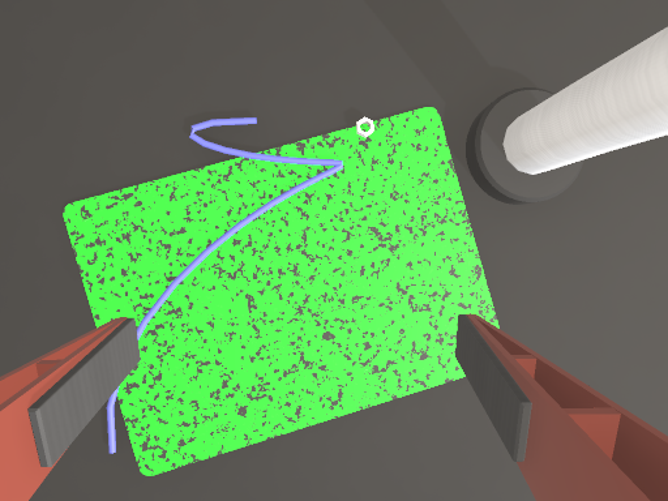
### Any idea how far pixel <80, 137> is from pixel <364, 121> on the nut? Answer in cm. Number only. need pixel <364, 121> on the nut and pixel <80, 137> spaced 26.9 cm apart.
22.1

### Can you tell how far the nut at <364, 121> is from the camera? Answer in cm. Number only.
33.7

